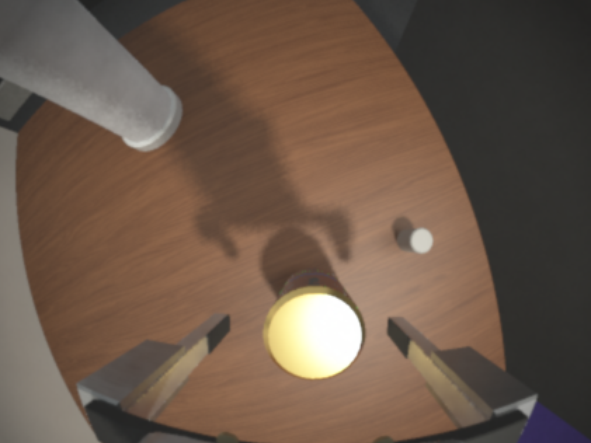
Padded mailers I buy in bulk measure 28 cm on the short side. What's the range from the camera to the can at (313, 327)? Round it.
15 cm
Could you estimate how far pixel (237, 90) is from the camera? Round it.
29 cm
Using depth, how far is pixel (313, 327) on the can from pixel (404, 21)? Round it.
185 cm
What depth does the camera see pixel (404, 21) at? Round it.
123 cm
